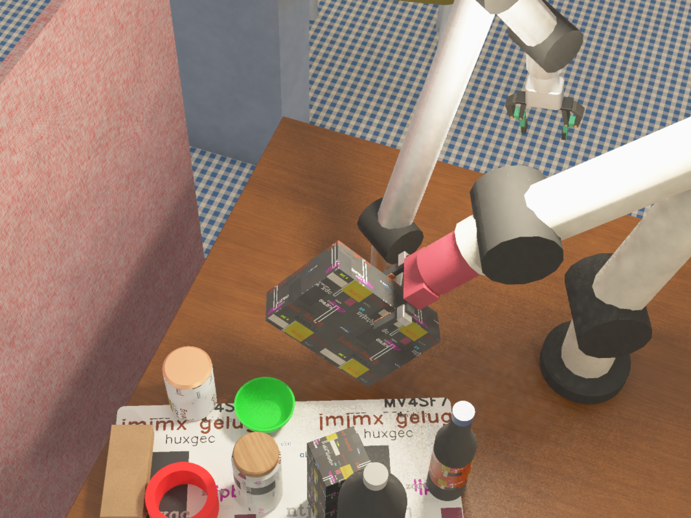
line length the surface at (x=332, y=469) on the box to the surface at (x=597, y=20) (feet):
7.2
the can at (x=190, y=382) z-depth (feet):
5.2
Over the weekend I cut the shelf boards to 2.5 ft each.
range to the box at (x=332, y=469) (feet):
4.7
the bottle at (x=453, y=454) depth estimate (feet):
4.9
